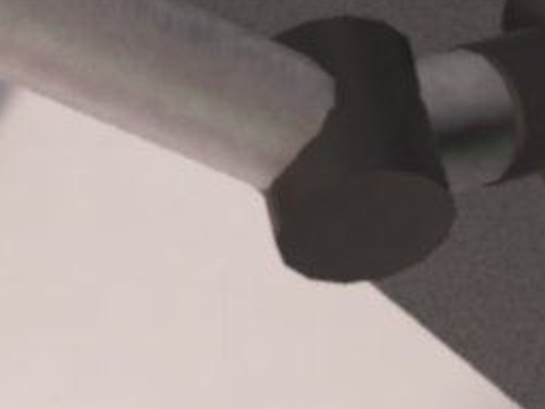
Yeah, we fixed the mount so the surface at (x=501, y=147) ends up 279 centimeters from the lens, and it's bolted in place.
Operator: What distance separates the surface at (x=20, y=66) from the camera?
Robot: 266 centimeters
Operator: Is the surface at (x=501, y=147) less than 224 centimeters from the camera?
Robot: no
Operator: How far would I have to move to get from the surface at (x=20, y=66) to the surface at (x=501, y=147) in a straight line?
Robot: 30 centimeters
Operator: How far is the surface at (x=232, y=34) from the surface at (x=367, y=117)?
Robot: 9 centimeters
